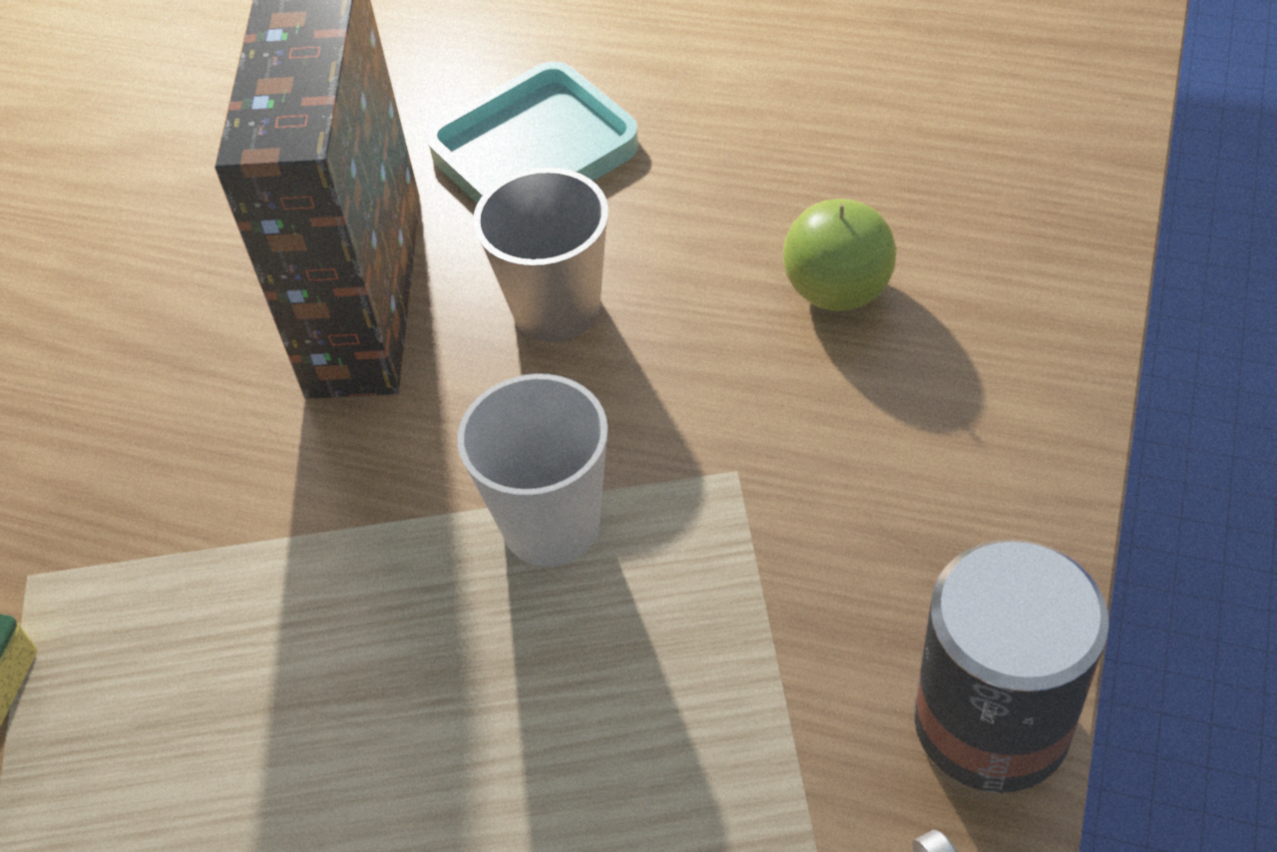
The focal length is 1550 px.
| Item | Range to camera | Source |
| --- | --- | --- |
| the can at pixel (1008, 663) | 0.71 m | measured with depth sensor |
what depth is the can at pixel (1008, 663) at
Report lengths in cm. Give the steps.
Distance ≈ 71.0 cm (given)
No estimate is needed, so the answer is 71.0 cm.
